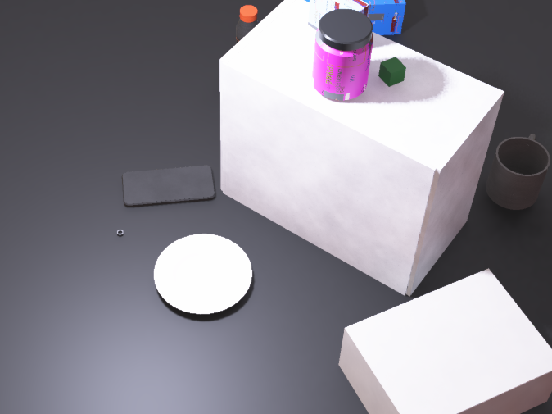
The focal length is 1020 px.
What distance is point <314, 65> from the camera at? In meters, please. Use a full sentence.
Point <314, 65> is at a depth of 1.37 meters.
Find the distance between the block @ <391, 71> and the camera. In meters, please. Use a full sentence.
Relative to the camera, the block @ <391, 71> sits at a depth of 1.39 meters.
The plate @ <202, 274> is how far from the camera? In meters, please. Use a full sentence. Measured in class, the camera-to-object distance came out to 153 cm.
The plate @ <202, 274> has a depth from the camera of 1.53 meters.
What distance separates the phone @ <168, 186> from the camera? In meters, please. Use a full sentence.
The distance between the lens and the phone @ <168, 186> is 1.63 meters.
